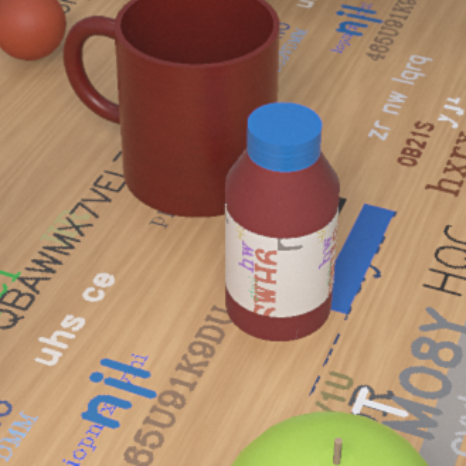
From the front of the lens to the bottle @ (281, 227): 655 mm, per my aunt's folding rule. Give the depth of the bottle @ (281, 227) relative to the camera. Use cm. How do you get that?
Depth ≈ 65.5 cm (your figure)
There's nothing to calculate: the depth is 65.5 cm.
